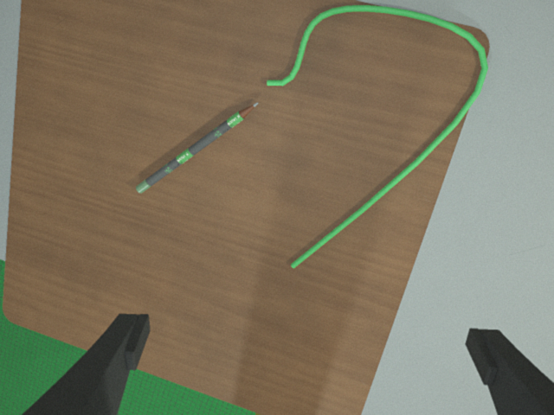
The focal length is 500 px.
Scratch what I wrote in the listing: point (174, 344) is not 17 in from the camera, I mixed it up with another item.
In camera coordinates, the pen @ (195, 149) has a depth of 17 in.
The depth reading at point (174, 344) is 20 in.
